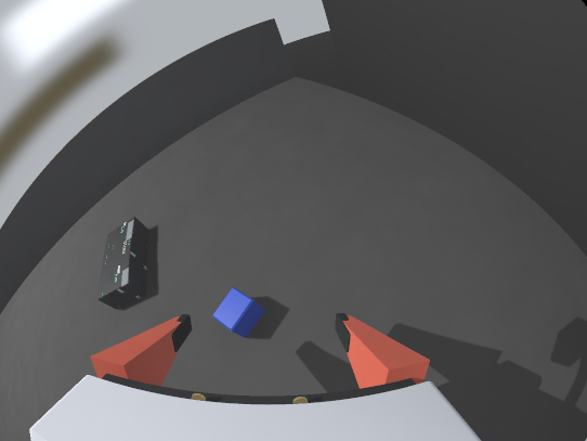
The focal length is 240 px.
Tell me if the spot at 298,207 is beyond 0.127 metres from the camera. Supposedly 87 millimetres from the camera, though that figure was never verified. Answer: yes
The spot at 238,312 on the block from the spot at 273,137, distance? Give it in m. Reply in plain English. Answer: approx 0.302 metres
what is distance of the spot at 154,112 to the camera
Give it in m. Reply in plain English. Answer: Looks like 0.466 metres.
